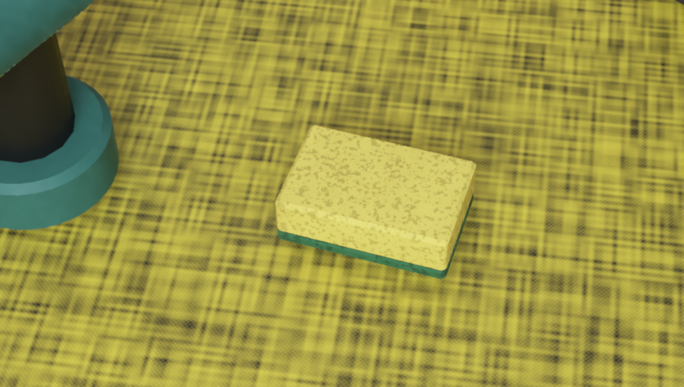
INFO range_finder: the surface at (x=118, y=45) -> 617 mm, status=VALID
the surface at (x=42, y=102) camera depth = 520 mm
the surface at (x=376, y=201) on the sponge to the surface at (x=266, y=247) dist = 48 mm
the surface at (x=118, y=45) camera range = 617 mm
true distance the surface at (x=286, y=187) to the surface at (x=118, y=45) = 130 mm
